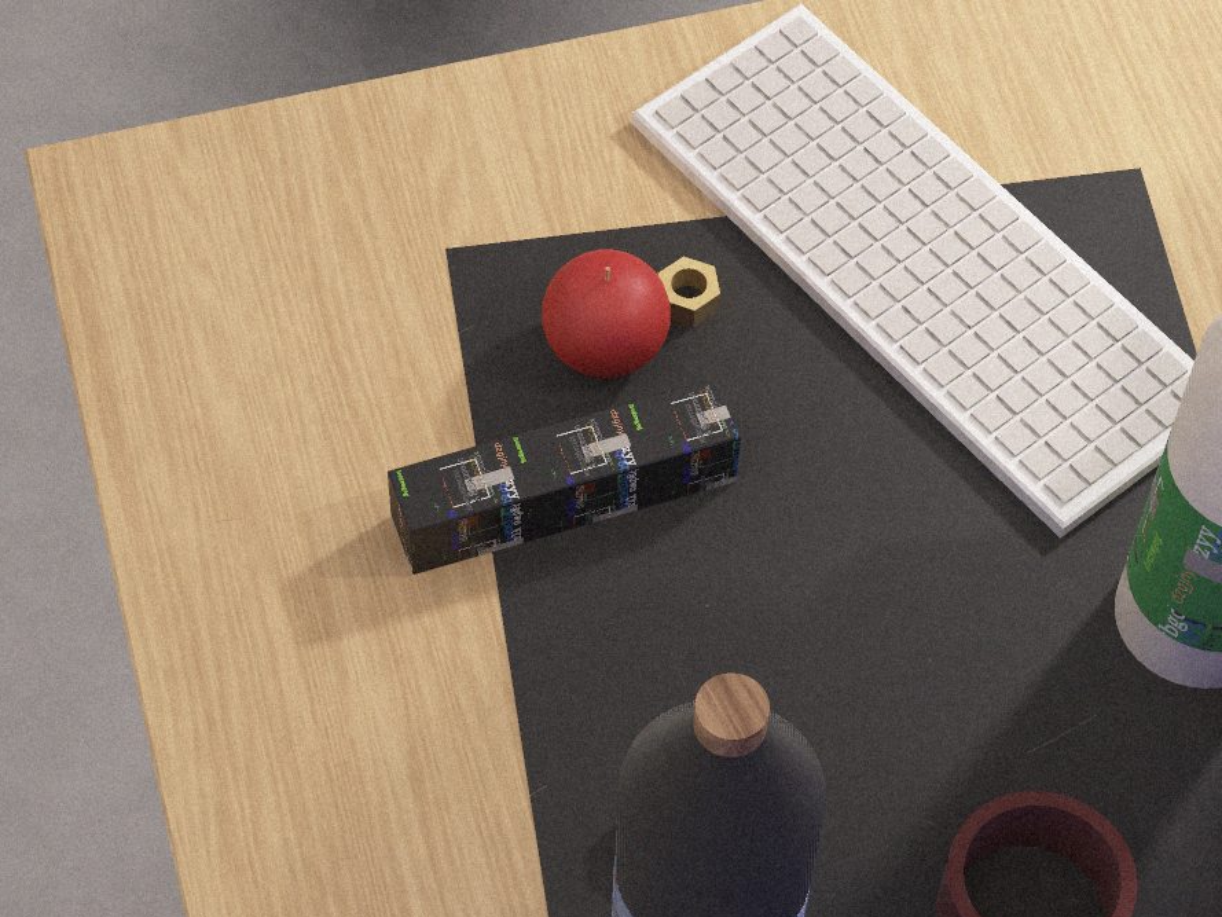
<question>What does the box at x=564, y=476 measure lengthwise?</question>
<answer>It's 0.19 m long.</answer>
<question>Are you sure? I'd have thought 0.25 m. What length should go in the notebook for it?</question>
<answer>It measures roughly 0.19 m.</answer>
